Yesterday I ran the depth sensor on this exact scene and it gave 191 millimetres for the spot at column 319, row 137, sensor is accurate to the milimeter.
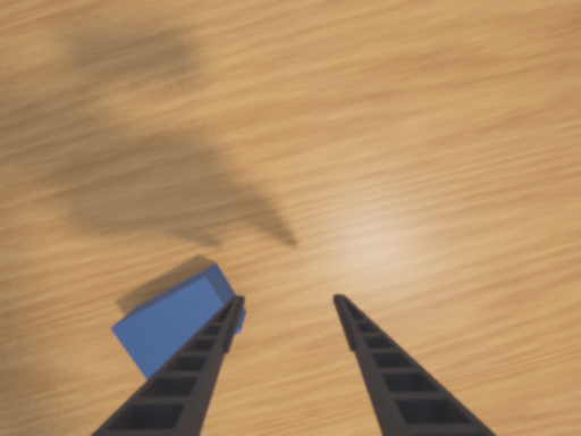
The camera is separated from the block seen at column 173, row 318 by 179 millimetres.
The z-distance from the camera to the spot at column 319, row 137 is 191 millimetres.
